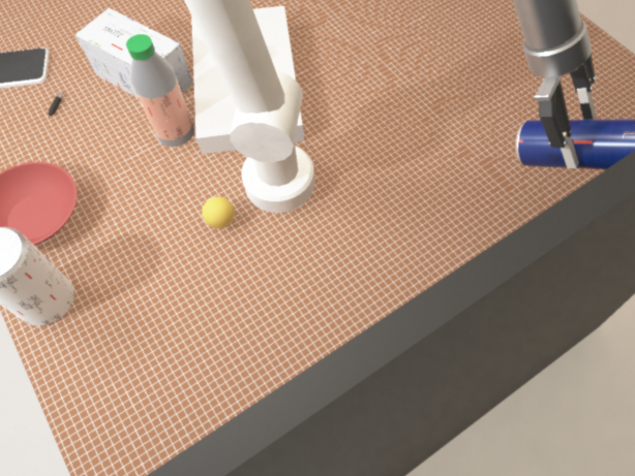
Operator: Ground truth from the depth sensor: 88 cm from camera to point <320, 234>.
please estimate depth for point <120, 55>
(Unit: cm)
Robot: ~95.6 cm
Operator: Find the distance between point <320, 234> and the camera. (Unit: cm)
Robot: 88 cm
